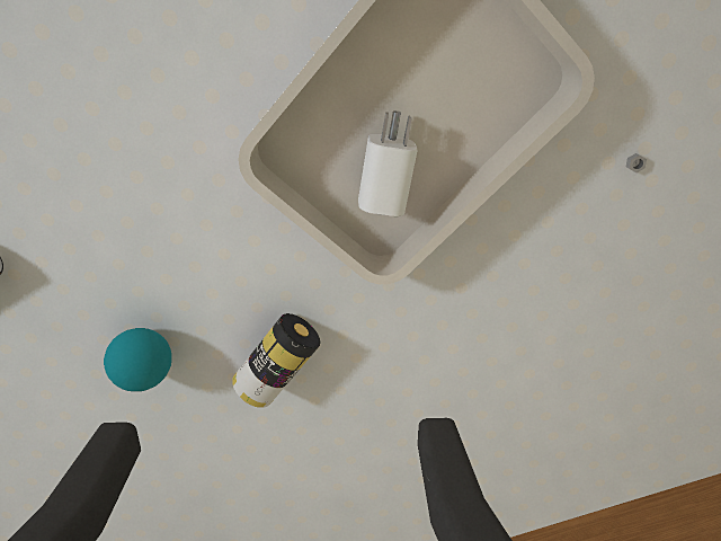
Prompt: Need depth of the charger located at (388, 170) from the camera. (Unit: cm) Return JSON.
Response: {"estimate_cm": 29.7}

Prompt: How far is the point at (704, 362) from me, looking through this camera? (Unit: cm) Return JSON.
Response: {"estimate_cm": 40.1}

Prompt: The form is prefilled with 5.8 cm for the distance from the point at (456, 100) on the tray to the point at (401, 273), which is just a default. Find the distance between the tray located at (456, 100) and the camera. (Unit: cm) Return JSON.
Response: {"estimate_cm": 31.2}

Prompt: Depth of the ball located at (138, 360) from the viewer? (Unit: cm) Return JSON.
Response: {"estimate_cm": 34.5}

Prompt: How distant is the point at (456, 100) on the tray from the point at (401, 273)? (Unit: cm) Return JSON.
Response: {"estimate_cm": 10.6}

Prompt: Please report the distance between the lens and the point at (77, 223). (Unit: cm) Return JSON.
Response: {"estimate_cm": 34.4}

